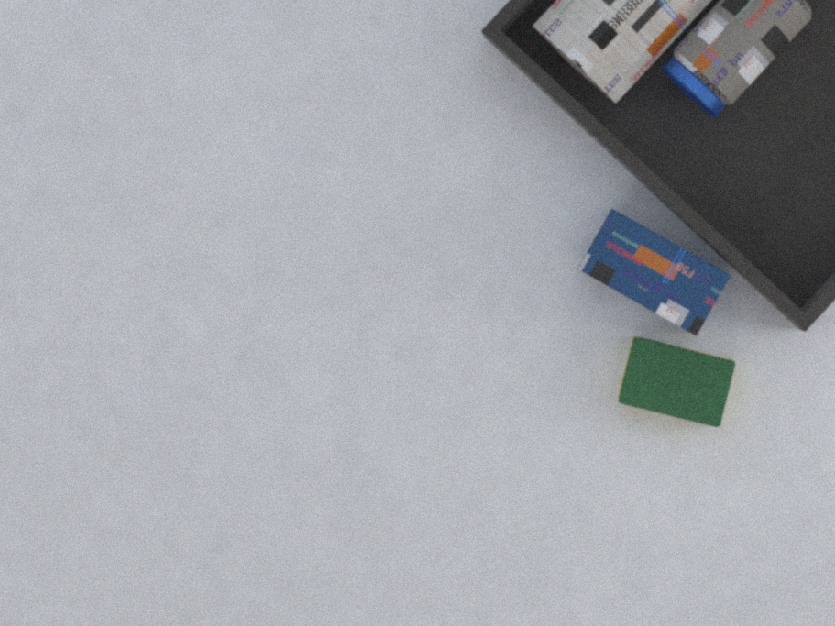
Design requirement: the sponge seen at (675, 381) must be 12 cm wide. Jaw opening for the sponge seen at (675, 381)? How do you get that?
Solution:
Depth ≈ 286.0 cm
Edge pixels: (668, 414), (684, 348)
Size in pixels = √((684 − 668)² + (414 − 348)²) = 68 px
Focal length ≈ 3120 px
Real size = depth × size in pixels / focal length = 286.0 × 68 / 3120 = 6.2 cm
